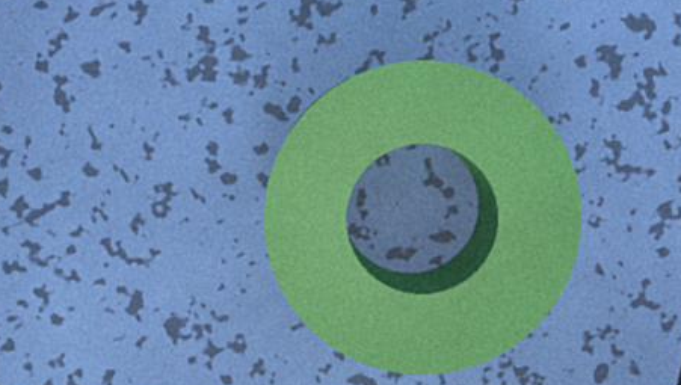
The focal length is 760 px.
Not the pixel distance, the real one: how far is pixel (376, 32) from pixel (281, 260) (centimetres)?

5.7 centimetres

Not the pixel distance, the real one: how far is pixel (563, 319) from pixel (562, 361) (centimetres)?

1 centimetre

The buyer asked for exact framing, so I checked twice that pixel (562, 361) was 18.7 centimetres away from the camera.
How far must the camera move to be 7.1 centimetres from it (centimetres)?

11.6 centimetres

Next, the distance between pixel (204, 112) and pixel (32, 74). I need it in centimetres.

4.1 centimetres

